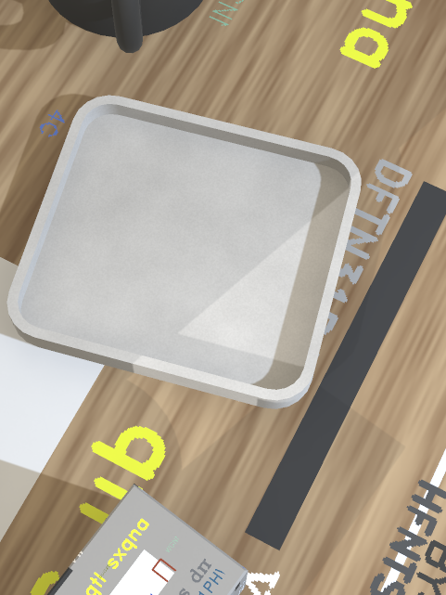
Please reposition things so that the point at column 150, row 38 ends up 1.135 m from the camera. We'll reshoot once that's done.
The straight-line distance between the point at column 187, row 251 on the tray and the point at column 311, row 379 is 0.071 m.
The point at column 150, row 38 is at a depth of 0.506 m.
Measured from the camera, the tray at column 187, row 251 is 0.467 m away.
